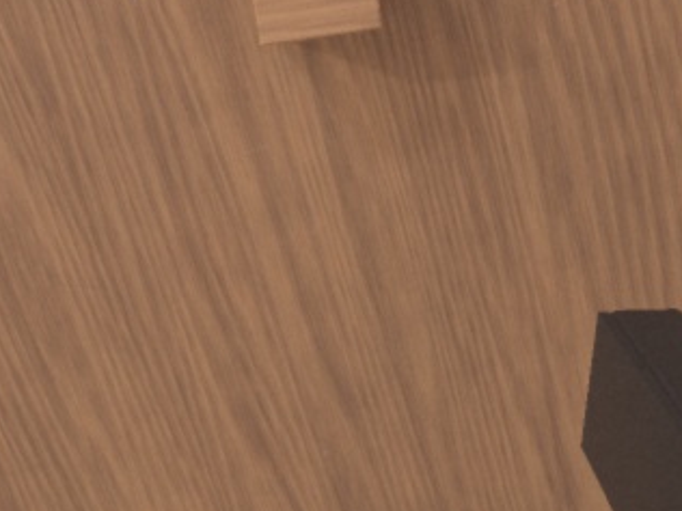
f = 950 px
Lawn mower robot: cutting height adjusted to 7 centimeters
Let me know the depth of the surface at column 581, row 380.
45 centimeters.
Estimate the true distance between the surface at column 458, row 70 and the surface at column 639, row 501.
31 centimeters.
